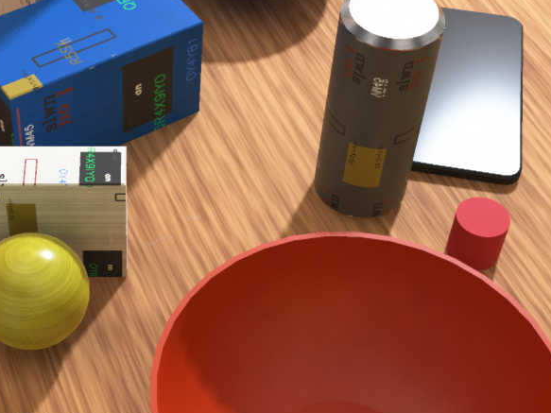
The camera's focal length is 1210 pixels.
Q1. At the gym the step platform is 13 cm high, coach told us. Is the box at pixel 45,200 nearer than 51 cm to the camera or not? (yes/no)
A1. No.

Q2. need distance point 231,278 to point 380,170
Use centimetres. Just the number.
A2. 13

